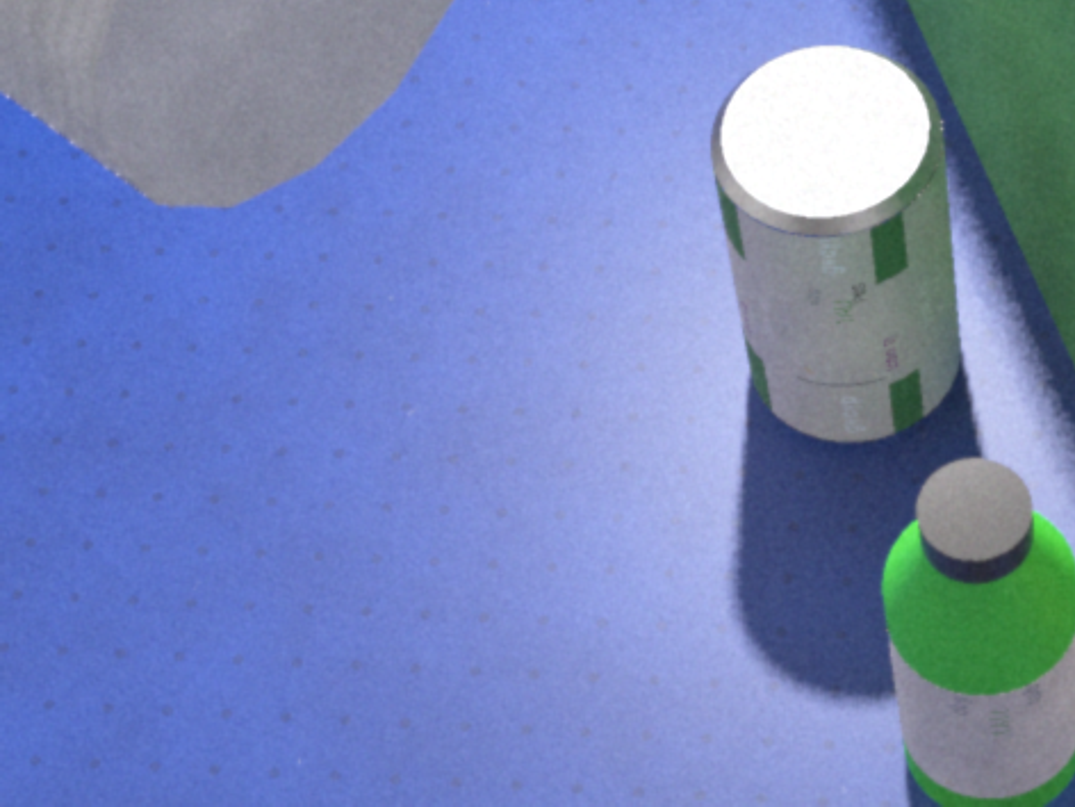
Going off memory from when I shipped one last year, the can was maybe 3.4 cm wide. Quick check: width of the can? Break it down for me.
Distance ≈ 98.9 cm
Opposite edges: (731, 253), (951, 234)
Span in pixels = sqrt((951 - 731)^2 + (253 - 234)^2) = 221 px
Focal length ≈ 3450 px
Real span = distance * span in pixels / focal length = 98.9 * 221 / 3450 = 6.3 cm
